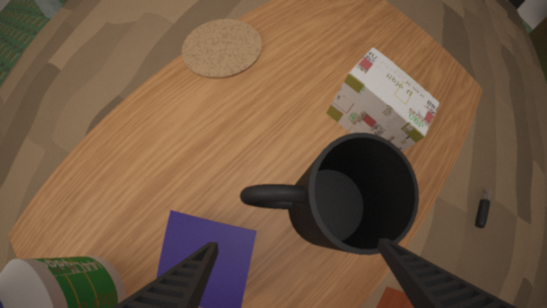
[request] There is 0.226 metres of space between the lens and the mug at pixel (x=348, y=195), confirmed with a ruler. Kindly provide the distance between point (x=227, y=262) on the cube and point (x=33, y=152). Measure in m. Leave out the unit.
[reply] 0.31
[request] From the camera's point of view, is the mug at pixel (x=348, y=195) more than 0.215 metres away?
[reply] yes
